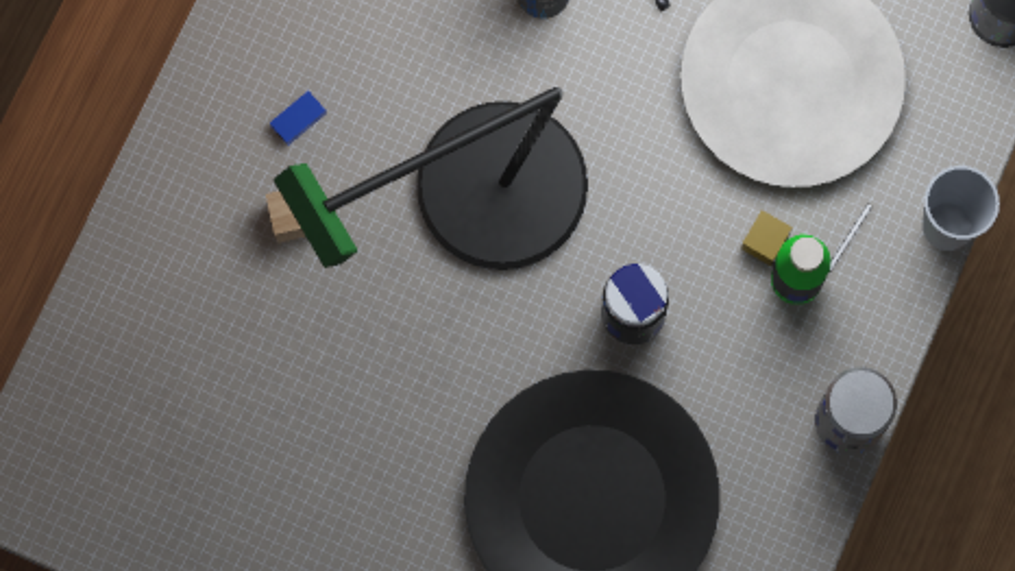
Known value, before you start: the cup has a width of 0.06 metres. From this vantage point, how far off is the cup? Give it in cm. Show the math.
Real size ≈ 6.0 cm (as stated)
Opposite edges: (926, 238), (986, 177)
Apparent size = √((986 − 926)² + (238 − 177)²) = 86 px
Focal length ≈ 3070 px
Distance from the camera = focal length × real size / apparent size = 3070 × 6.0 / 86 = 214.2 cm
